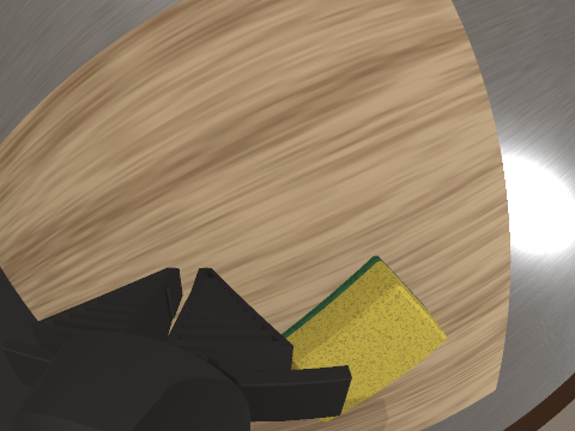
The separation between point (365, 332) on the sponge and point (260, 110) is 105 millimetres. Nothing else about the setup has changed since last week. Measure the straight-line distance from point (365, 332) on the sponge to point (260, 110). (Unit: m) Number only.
0.105
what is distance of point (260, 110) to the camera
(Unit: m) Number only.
0.117
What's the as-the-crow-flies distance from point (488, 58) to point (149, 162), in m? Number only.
0.176
